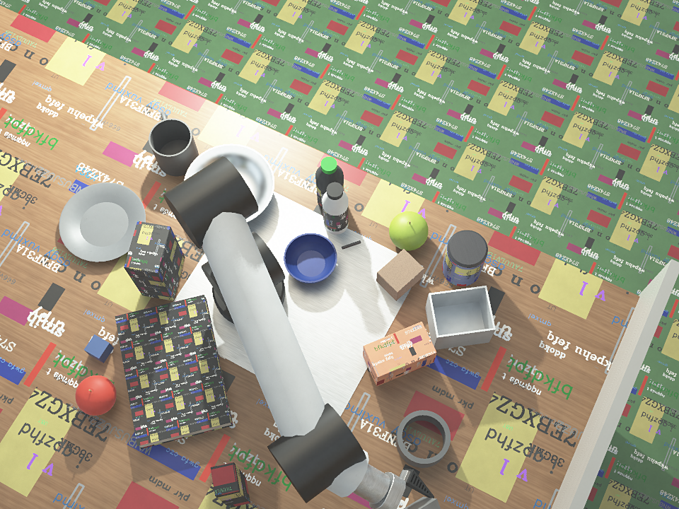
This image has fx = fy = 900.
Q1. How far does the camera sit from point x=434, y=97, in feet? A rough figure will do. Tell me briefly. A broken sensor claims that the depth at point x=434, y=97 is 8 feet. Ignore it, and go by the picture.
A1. It's about 9 feet away.

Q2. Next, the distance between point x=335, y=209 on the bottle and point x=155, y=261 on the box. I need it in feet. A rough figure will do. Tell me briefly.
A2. I'd say 1 foot.

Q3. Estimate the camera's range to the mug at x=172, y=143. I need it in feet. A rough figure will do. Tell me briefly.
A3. Around 6 feet.

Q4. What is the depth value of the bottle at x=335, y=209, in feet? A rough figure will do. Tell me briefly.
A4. 5 feet, roughly.

